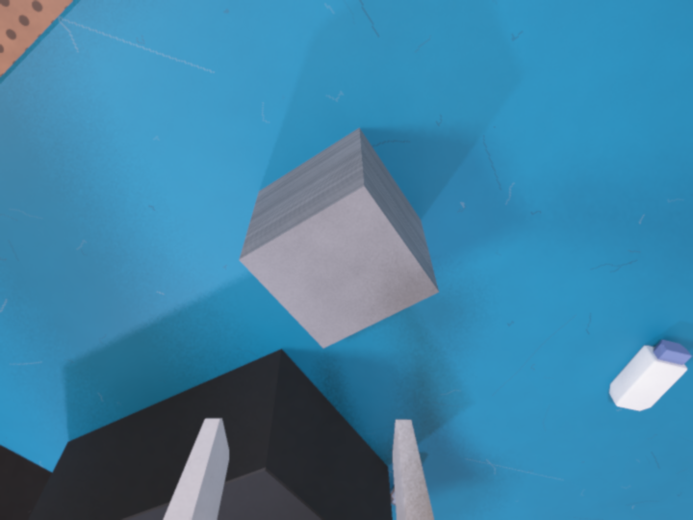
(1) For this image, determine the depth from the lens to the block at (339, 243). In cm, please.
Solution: ~18.8 cm.
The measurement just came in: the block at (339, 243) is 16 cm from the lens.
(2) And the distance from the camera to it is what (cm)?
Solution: 16 cm.
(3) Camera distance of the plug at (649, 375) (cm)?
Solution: ~24.8 cm.
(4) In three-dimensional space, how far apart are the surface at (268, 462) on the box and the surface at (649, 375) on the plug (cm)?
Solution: ~18.7 cm.
